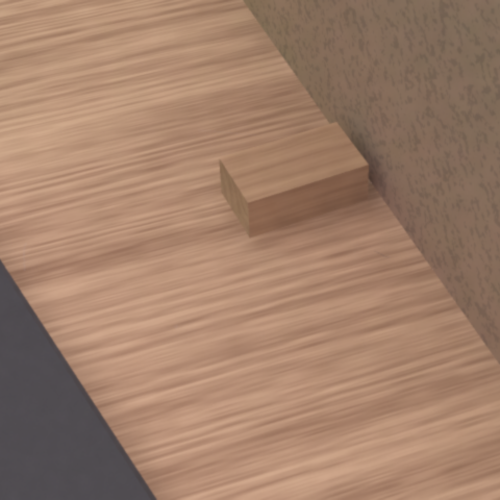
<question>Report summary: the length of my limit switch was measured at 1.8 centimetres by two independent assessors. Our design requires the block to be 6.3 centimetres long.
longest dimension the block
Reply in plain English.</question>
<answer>Somewhere around 5 centimetres.</answer>
